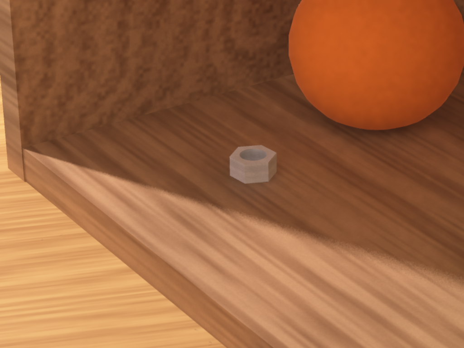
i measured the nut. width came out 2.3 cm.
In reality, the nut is 2.3 cm wide.
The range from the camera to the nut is 83.1 cm.
